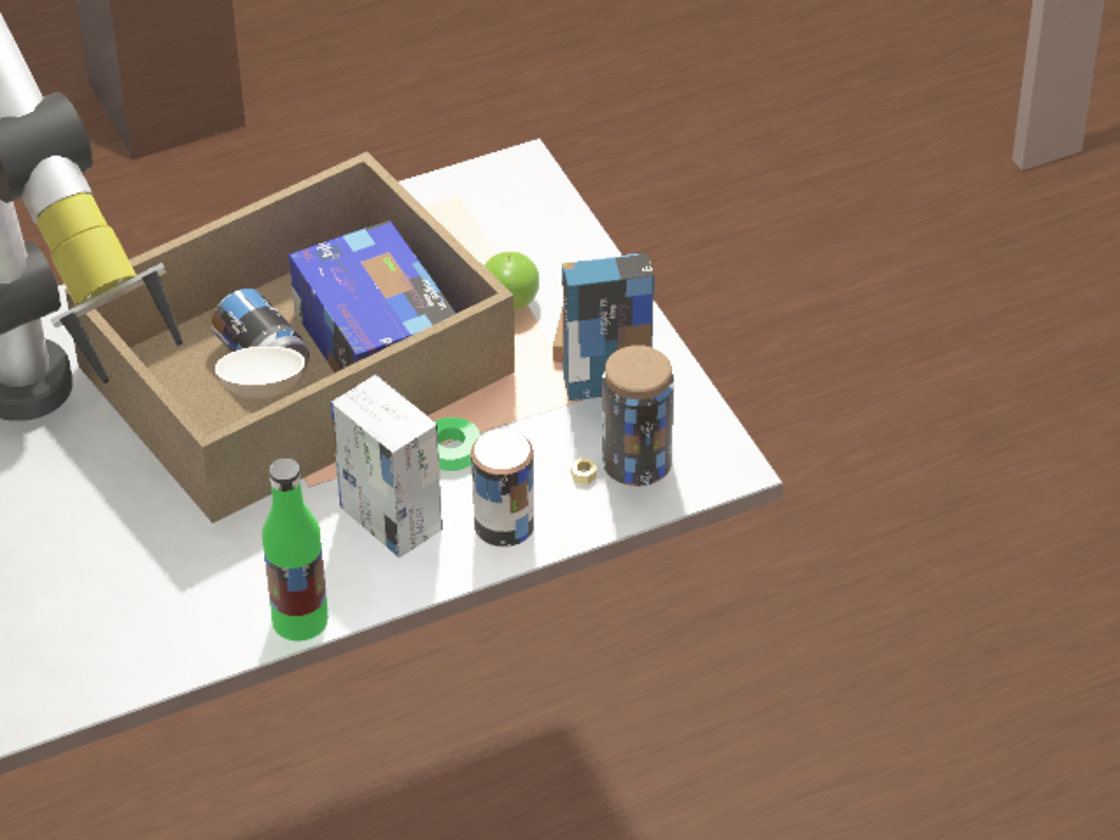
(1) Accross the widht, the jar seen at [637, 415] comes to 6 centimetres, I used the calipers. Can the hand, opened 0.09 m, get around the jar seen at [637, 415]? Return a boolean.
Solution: True
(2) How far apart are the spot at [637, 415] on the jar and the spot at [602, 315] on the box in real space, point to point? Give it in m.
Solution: 0.12 m.
